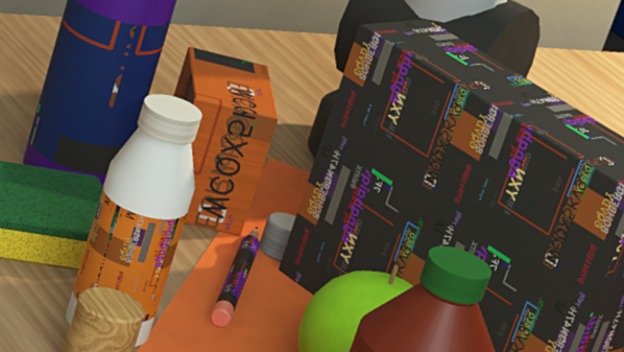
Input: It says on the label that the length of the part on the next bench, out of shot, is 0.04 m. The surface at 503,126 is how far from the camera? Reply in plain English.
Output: About 1.25 m from the camera.
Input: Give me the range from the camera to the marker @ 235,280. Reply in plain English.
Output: Approximately 1.31 m.
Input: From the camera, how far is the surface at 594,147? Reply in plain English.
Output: 1.24 m.
